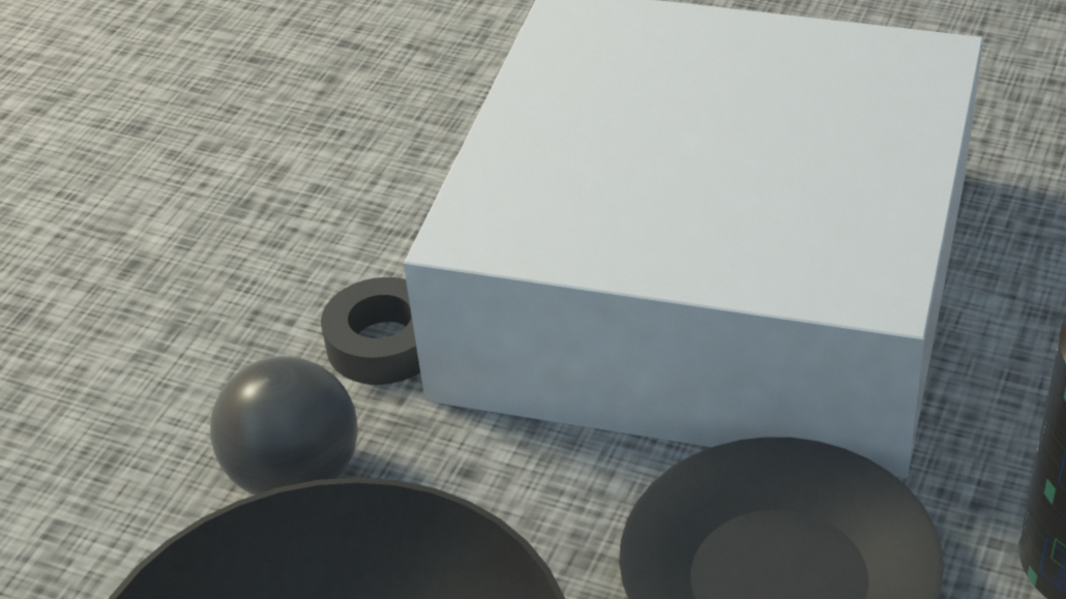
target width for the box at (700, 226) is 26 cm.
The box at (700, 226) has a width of 23.8 cm.
